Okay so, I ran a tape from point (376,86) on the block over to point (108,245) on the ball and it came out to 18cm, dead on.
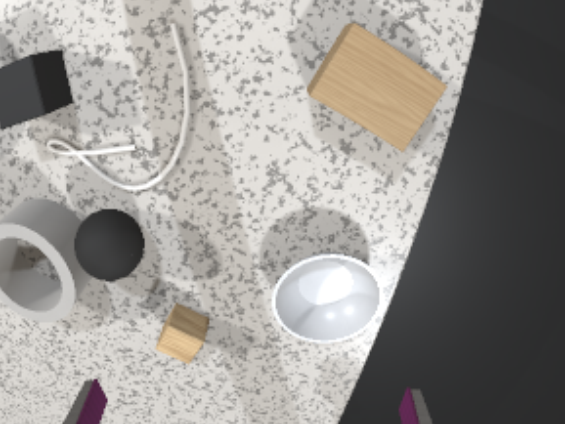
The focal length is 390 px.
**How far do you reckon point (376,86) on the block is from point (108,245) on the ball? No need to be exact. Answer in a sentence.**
It's 18cm, as stated.

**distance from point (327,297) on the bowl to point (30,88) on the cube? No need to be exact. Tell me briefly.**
Straight line: 25cm.

